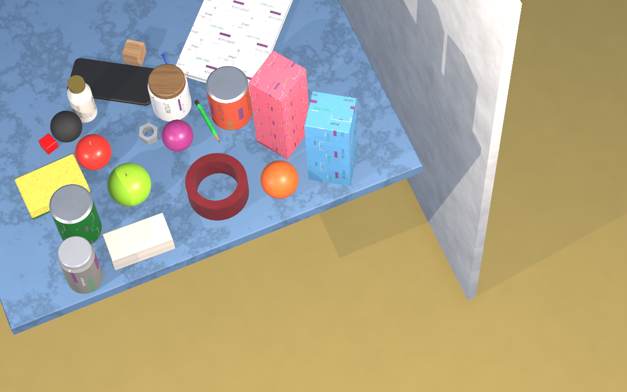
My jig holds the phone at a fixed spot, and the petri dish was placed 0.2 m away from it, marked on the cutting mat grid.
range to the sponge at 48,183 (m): 2.8
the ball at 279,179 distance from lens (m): 2.8
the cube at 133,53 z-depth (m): 3
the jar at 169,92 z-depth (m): 2.8
